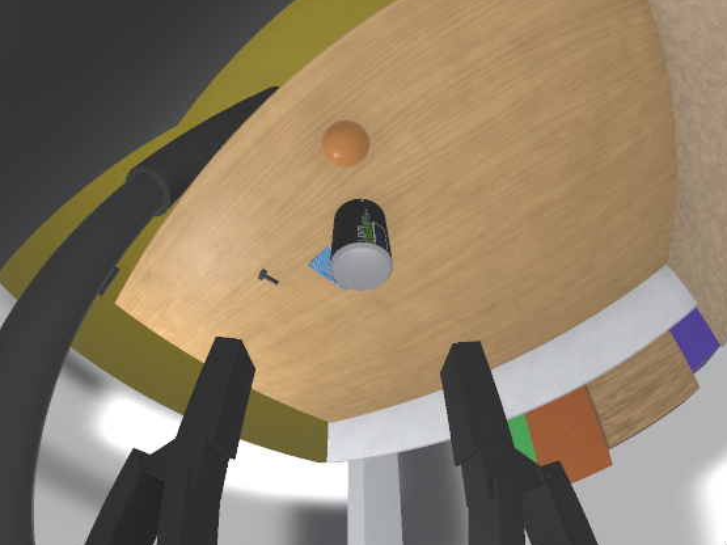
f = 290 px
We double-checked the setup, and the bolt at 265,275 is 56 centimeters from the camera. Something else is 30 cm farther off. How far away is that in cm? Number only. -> 86
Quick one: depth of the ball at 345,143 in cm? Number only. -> 34.7
